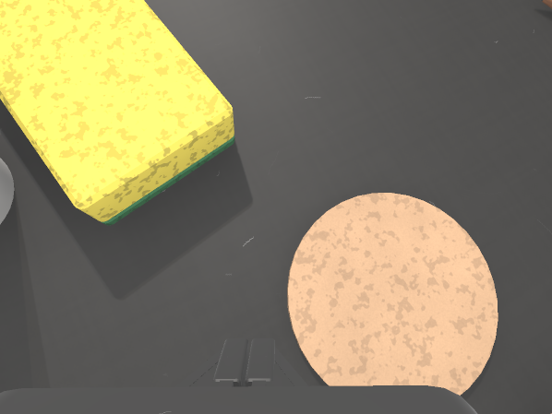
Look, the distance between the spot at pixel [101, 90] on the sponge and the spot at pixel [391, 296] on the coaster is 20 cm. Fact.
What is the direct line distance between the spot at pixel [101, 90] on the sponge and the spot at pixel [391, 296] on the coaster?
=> 20 cm
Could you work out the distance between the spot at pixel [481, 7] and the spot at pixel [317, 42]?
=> 14 cm
